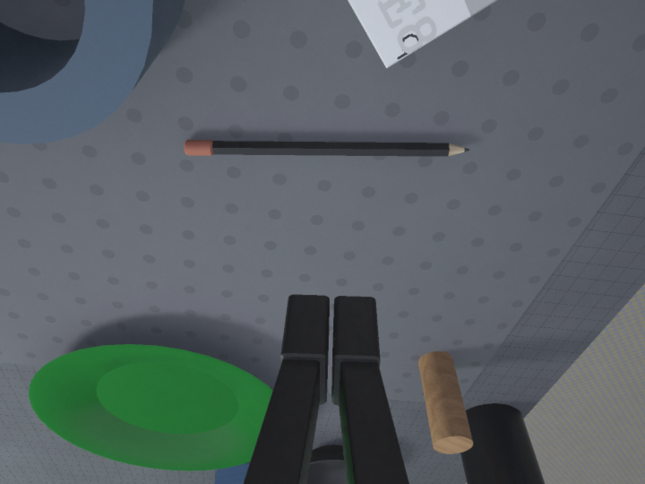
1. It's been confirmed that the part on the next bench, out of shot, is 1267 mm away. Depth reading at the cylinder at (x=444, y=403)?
293 mm.
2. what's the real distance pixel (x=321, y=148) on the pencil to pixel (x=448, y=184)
67 mm.
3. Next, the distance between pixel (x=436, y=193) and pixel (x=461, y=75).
60 mm.
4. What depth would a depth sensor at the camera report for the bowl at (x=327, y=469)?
445 mm.
